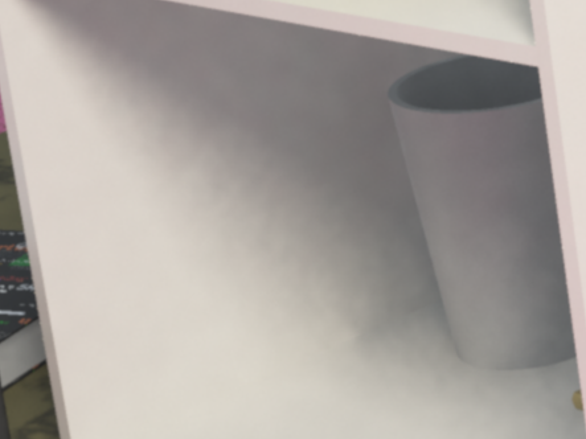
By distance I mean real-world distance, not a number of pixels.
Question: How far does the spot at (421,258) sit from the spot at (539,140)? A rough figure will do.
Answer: 0.1 m.

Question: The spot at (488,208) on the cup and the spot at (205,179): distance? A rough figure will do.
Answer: 0.1 m.

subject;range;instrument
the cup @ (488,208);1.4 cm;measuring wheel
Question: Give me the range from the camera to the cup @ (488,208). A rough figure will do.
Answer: 1.4 cm can't be right. It looks like about 1.4 m.

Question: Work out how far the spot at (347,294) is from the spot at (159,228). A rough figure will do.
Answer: 0.1 m.

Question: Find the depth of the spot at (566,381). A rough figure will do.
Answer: 1.4 m.

